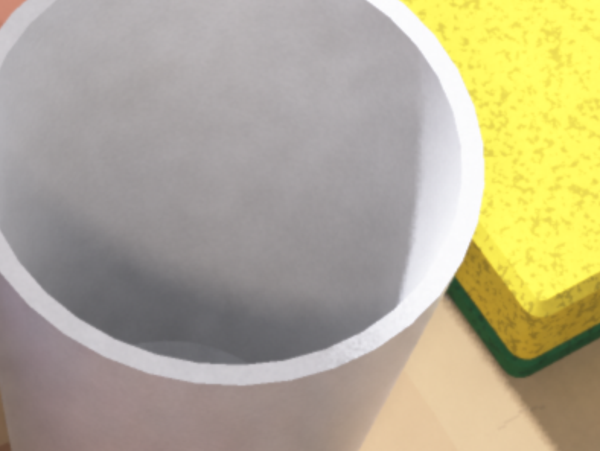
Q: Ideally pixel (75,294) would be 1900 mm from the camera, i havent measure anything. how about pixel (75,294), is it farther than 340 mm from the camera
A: Yes
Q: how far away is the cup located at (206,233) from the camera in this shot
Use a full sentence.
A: Relative to the camera, the cup located at (206,233) sits at a depth of 526 mm.
